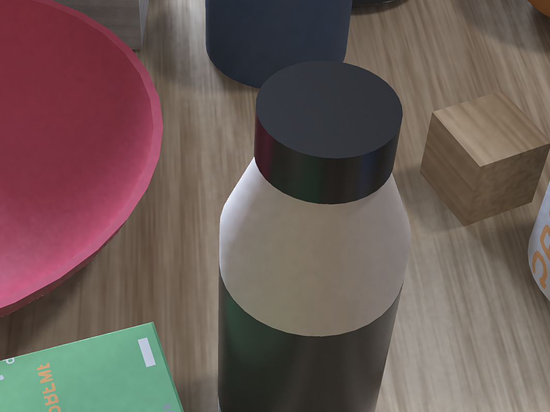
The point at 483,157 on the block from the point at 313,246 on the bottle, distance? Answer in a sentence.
Measured point to point, the point at 483,157 on the block and the point at 313,246 on the bottle are 5.3 in apart.
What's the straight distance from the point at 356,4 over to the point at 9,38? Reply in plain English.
Straight-line distance, the point at 356,4 to the point at 9,38: 5.7 in.
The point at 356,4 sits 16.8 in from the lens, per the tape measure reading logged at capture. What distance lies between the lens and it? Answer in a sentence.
In camera coordinates, the point at 356,4 has a depth of 16.8 in.
